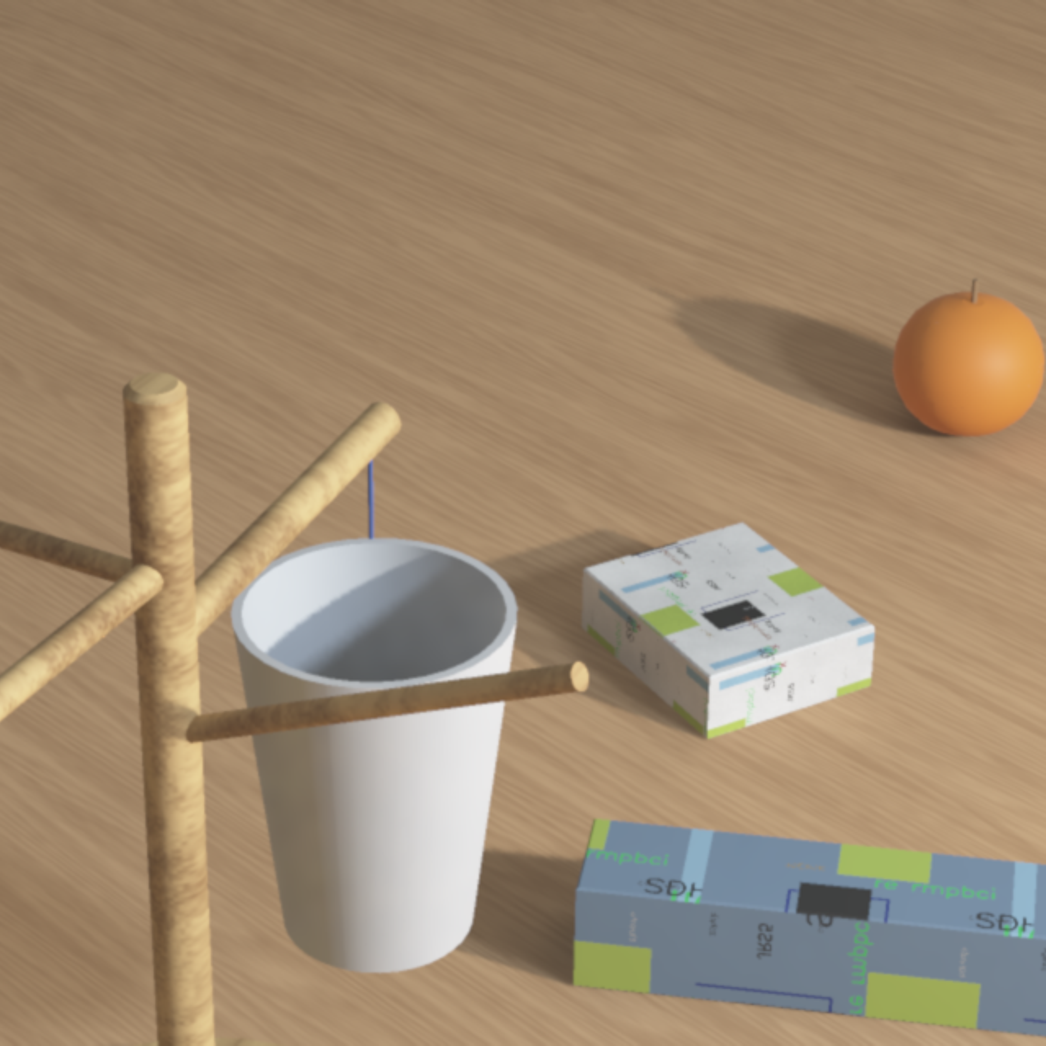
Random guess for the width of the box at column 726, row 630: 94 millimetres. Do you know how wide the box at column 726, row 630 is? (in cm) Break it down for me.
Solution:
Distance: about 127.8 cm
Endpoints: (620, 661), (836, 597)
Apparent span = sqrt((836 - 620)^2 + (661 - 597)^2) = 225 px
Focal length: about 3400 px
Actual span = distance * apparent span / focal length = 127.8 * 225 / 3400 = 8.5 cm
